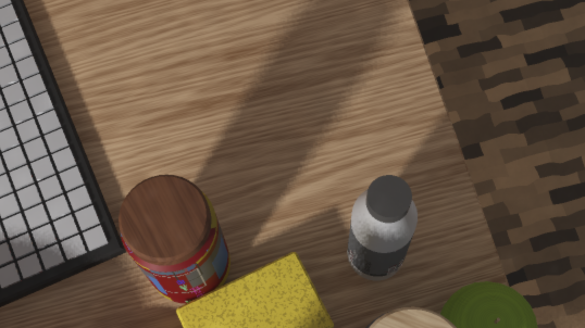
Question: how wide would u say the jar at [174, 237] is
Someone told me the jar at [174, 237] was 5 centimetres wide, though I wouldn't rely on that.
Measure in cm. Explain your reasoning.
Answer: Depth ~ 62.6 cm
Endpoints: (132, 258), (215, 216)
Size in the image = sqrt((215 - 132)**2 + (258 - 216)**2) = 93 px
Focal length ~ 900 px
Physical size = depth * size in the image / focal length = 62.6 * 93 / 900 = 6.5 cm
